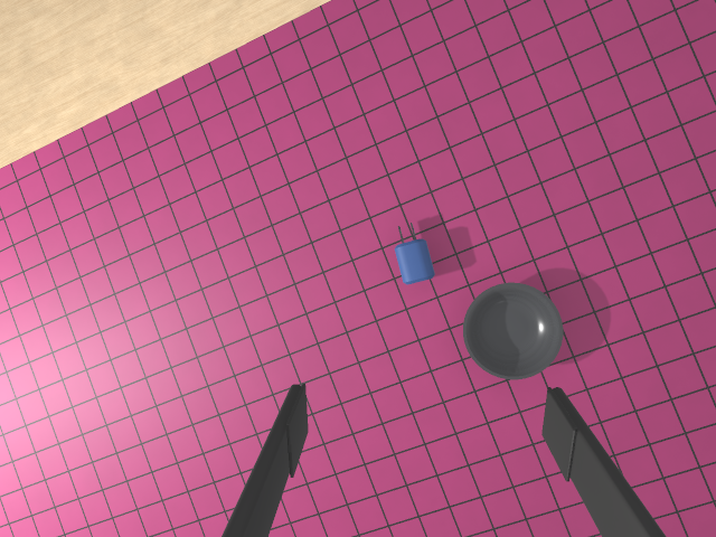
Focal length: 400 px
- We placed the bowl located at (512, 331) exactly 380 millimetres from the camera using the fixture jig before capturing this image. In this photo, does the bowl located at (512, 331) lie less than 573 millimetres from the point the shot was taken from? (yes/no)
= yes
